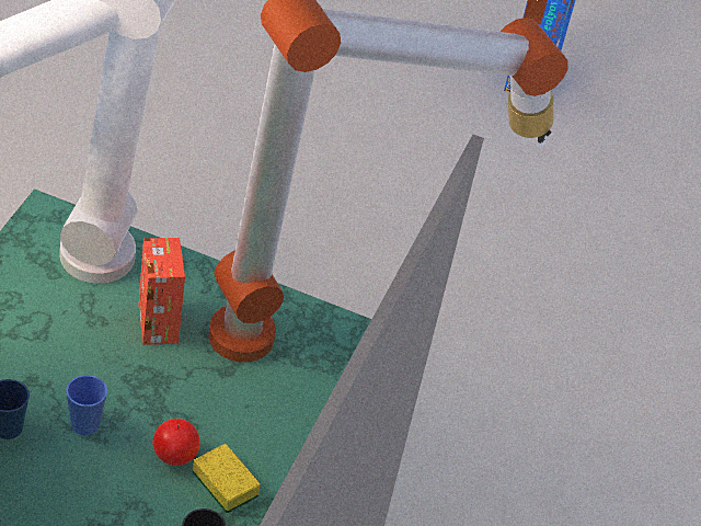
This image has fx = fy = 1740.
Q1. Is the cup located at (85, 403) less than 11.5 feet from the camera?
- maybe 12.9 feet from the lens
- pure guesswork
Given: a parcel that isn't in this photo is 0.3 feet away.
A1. Yes

